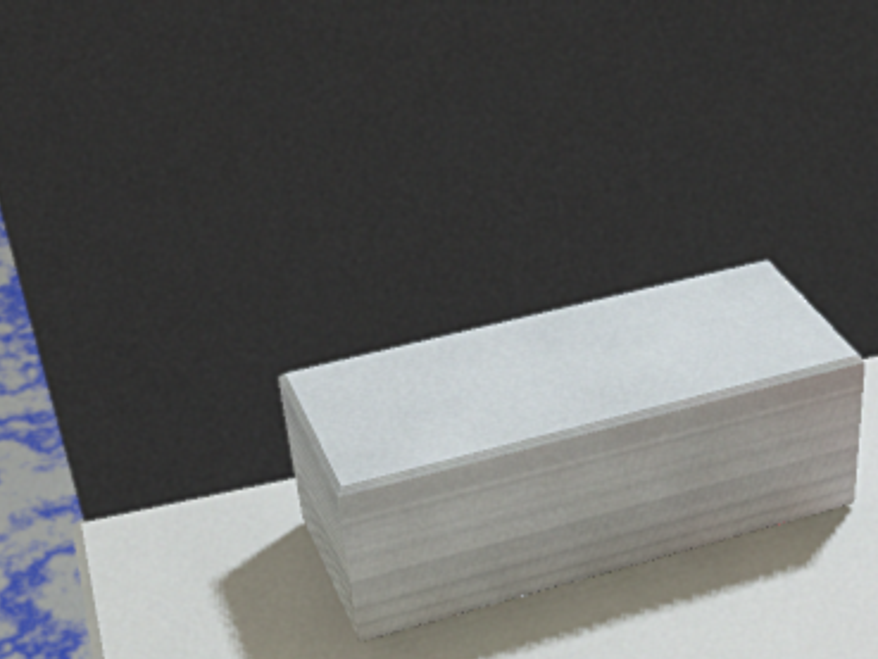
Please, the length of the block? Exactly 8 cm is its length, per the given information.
8 cm

